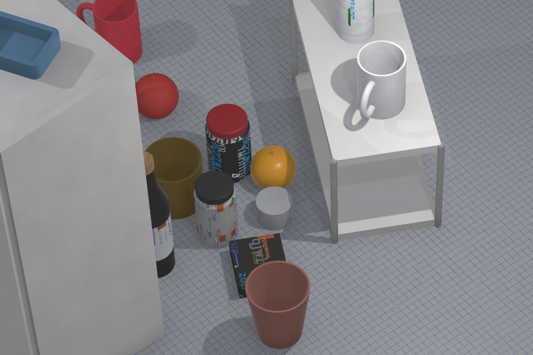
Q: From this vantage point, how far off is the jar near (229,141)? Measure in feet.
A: 10.6 feet.
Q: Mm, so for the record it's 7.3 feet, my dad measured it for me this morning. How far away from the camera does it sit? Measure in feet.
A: 7.3 feet.
